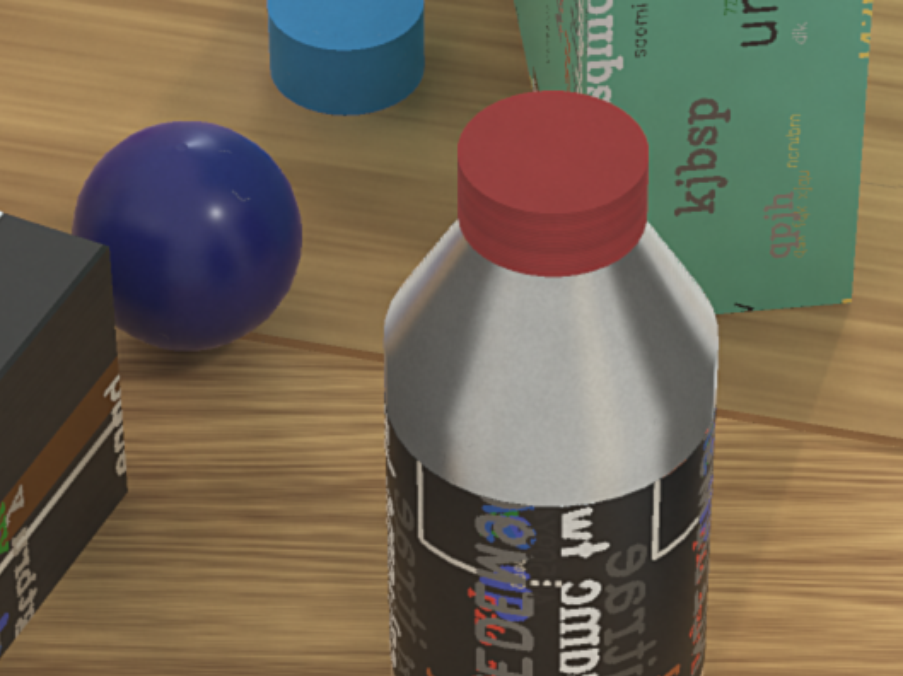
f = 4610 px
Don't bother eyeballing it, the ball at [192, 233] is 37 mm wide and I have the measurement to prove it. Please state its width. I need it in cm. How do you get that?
Physical size = 3.7 cm (as stated)
So the width is 3.7 cm.
